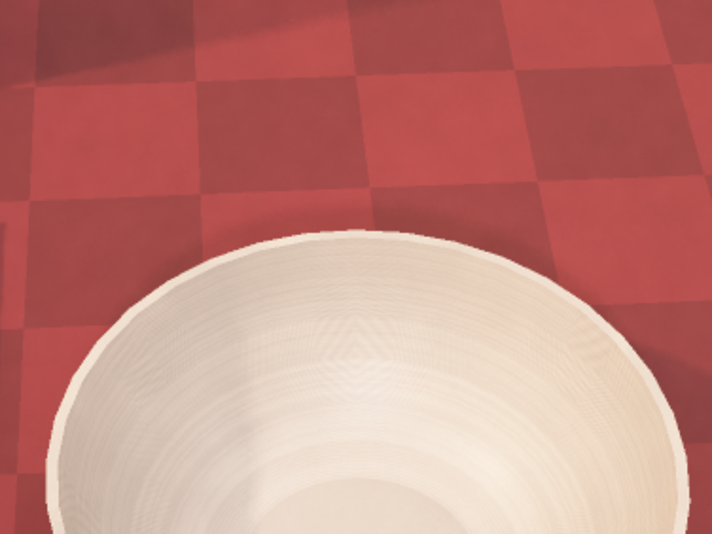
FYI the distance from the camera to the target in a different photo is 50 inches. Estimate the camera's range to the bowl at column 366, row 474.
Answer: In camera coordinates, the bowl at column 366, row 474 has a depth of 22.8 inches.
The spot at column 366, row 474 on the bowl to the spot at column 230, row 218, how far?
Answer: The straight-line distance between the spot at column 366, row 474 on the bowl and the spot at column 230, row 218 is 4.6 inches.
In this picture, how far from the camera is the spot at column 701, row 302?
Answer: Along the camera's viewing axis, the spot at column 701, row 302 is 25 inches out.
